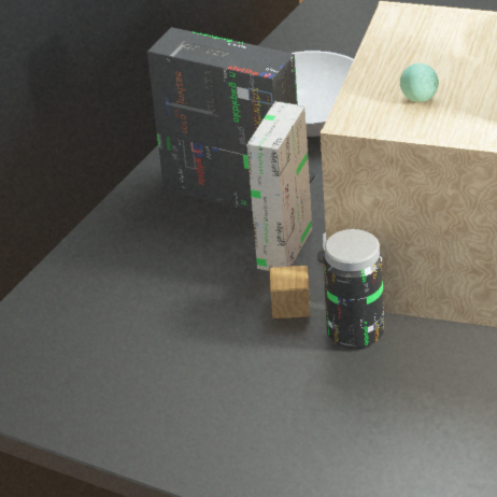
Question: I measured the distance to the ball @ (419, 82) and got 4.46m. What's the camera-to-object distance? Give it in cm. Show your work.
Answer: Distance from the camera = 446.0 cm, as given
So the depth is 446.0 cm.
